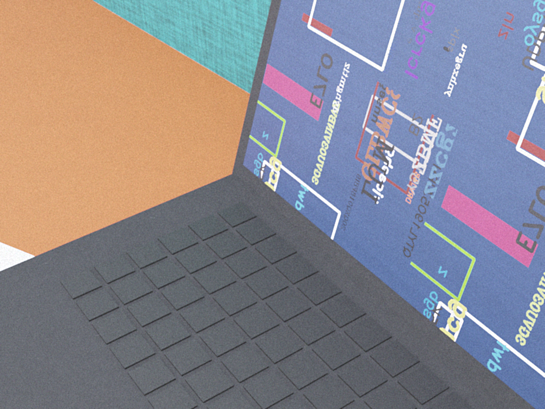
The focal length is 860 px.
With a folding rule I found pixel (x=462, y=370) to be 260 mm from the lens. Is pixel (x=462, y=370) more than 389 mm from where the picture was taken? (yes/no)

No.

